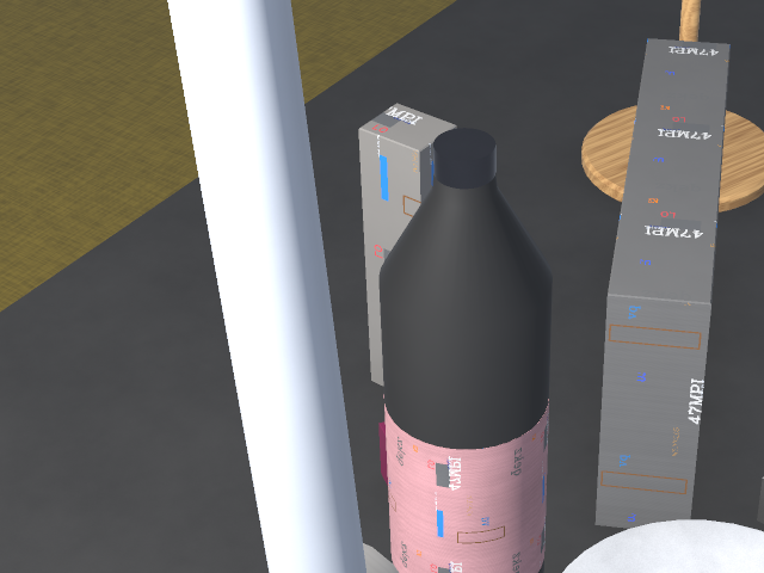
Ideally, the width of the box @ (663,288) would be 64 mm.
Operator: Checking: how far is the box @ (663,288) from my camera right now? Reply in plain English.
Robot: 947 mm from the camera.
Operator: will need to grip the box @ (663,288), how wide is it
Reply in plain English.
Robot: About 57 mm.
